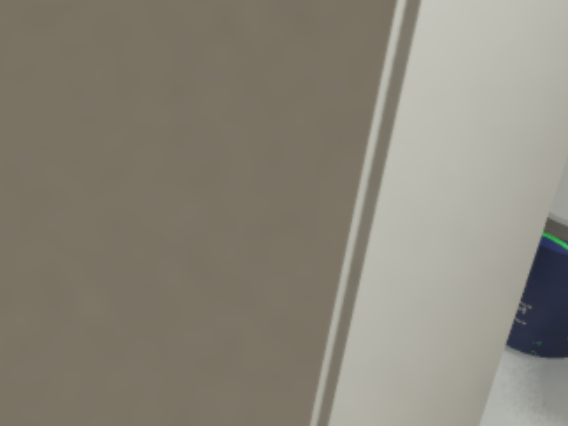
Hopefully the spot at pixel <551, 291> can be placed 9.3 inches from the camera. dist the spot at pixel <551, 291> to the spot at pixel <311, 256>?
~19.8 inches
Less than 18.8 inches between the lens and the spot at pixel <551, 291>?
no
